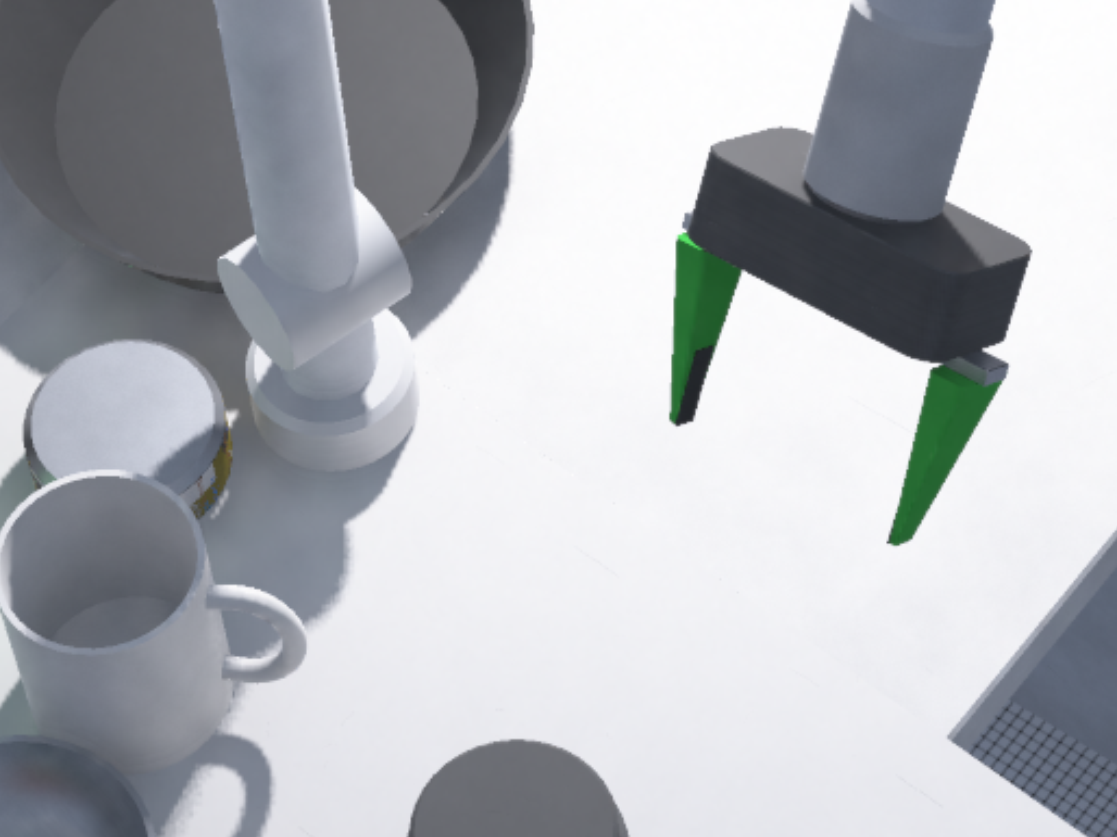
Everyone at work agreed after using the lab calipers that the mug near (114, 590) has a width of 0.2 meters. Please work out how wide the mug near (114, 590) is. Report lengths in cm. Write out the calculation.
Real size ≈ 20.0 cm (given)
So the width is 20.0 cm.
